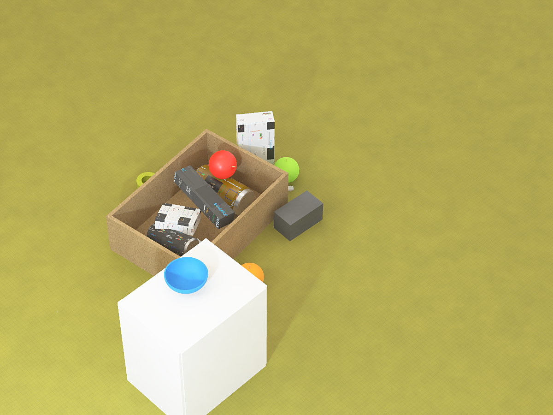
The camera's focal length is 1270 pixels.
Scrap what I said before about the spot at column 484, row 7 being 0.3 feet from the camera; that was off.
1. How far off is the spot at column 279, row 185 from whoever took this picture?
about 10.3 feet
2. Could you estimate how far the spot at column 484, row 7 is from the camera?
about 12.4 feet
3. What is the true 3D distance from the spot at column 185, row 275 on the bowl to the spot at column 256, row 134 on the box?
about 2 feet
